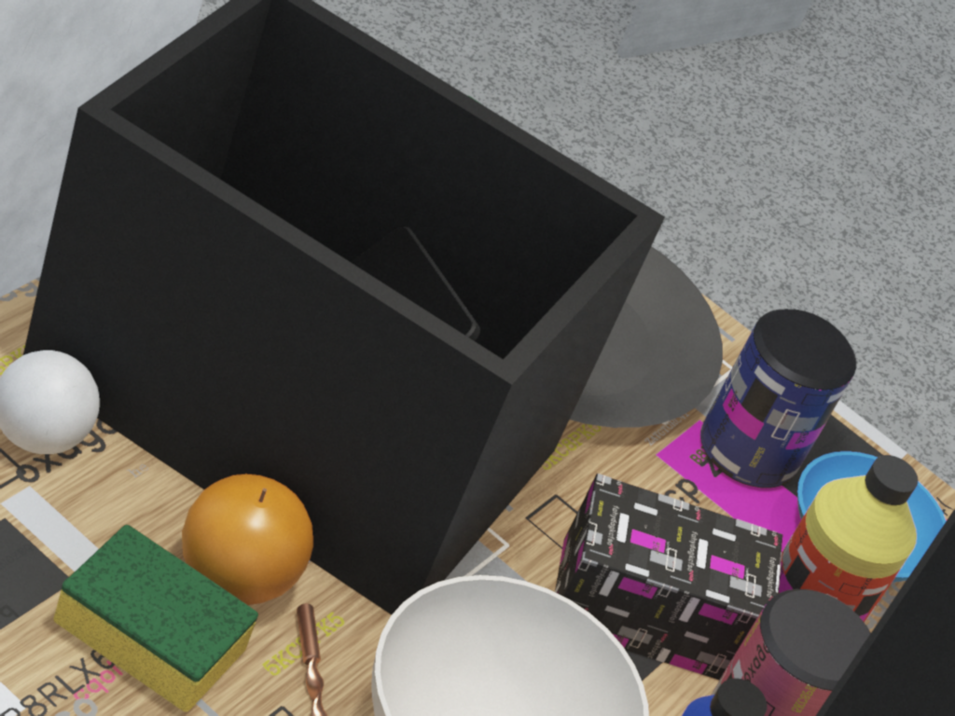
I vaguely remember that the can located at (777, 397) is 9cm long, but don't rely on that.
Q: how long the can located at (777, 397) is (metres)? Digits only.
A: 0.13
